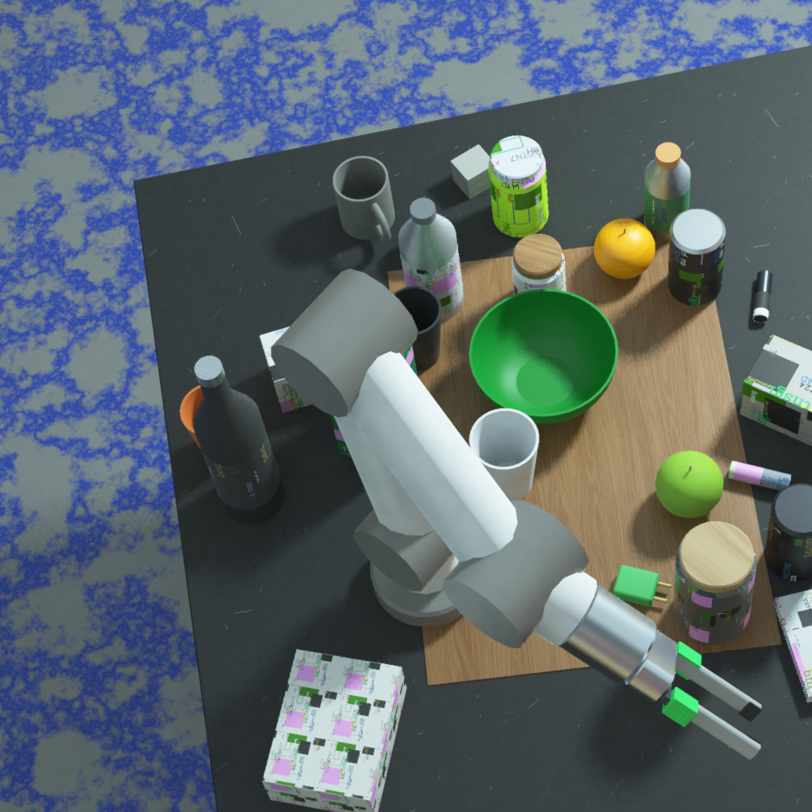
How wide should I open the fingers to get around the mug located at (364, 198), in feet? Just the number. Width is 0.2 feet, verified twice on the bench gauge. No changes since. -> 0.2
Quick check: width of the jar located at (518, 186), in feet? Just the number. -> 0.2
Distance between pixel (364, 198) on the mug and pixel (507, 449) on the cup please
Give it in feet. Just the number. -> 1.2
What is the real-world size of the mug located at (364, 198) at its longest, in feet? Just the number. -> 0.3
